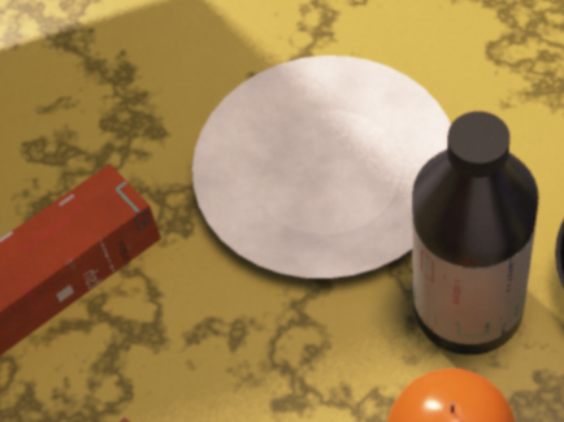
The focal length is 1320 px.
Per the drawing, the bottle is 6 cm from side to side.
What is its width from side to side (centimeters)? 6 centimeters.
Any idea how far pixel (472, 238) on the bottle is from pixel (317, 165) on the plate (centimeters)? 19.1 centimeters.
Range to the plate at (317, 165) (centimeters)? 79.5 centimeters.
